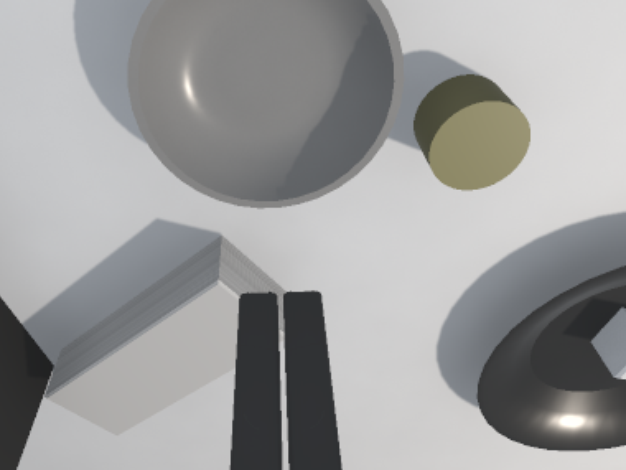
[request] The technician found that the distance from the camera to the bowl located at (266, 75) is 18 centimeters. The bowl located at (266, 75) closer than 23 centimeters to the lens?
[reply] yes
